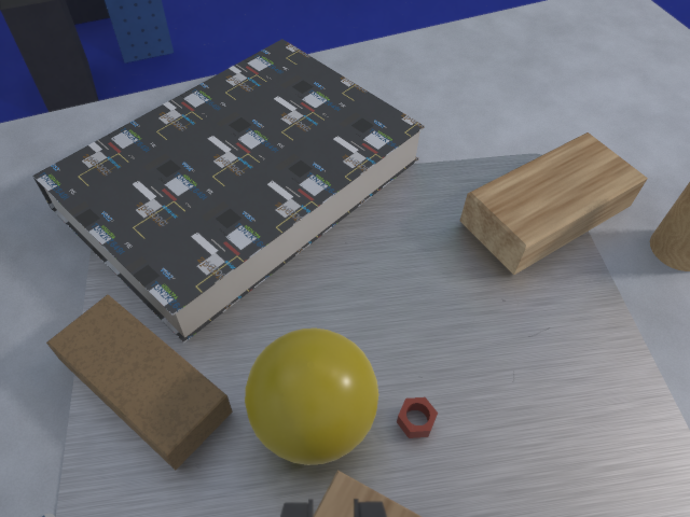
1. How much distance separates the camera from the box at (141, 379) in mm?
264
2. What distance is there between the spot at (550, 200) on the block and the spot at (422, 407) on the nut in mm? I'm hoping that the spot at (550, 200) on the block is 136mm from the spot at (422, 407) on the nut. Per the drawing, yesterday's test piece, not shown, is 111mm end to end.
138
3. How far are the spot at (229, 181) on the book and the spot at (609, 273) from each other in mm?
218
